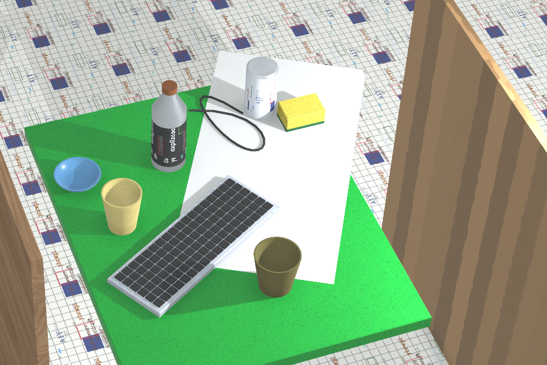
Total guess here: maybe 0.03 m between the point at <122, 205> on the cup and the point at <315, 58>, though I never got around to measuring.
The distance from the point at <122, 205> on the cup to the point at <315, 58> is 1.47 m.
